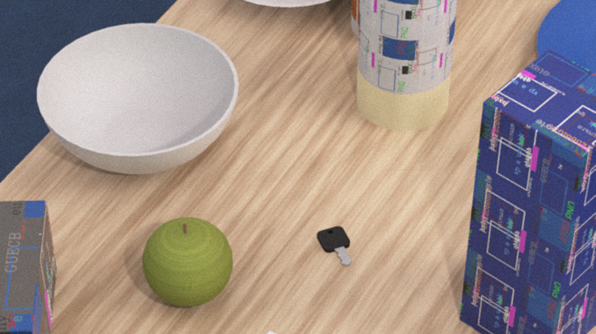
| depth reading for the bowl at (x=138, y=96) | 4.5 feet. |
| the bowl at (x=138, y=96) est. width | 0.5 feet. |
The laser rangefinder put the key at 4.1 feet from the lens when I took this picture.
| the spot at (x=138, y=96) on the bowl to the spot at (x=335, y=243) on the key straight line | 0.8 feet. |
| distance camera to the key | 4.1 feet. |
